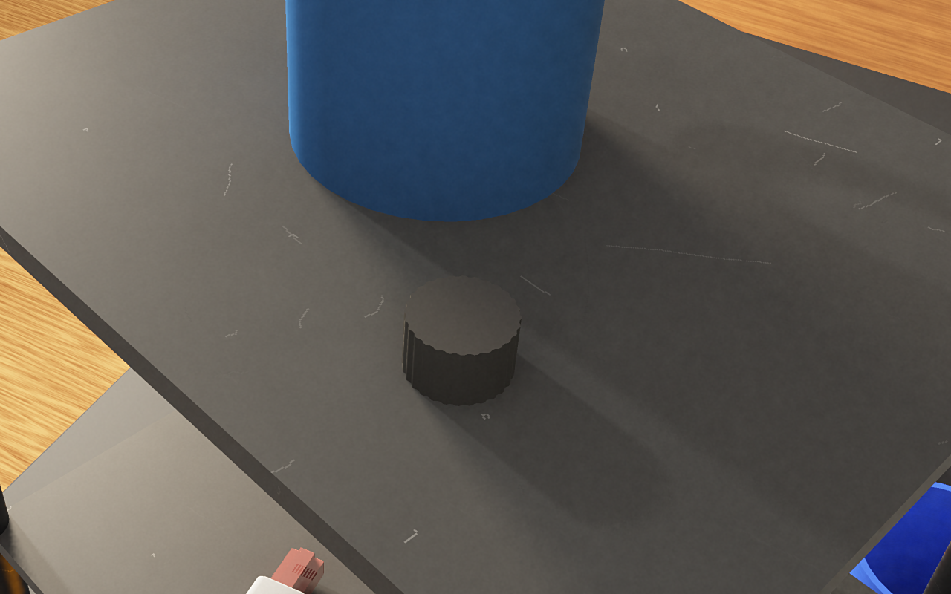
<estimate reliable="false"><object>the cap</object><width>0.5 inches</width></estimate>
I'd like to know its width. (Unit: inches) The physical width of the cap comes out to 0.9 inches.
